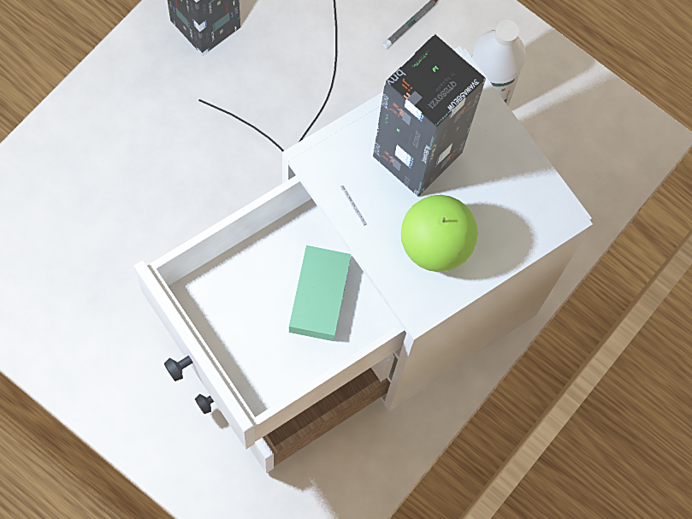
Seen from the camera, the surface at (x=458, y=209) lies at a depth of 153 cm.
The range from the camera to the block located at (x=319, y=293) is 166 cm.
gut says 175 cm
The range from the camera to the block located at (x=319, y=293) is 166 cm.
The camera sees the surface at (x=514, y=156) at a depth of 163 cm.
